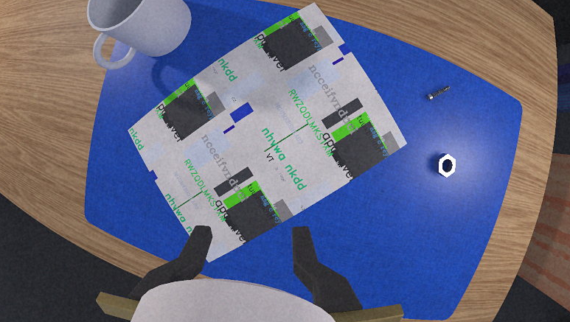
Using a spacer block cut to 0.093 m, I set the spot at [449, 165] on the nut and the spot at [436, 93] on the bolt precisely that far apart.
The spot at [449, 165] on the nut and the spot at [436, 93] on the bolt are 0.093 m apart.
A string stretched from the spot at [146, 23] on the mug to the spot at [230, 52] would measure 0.109 m.
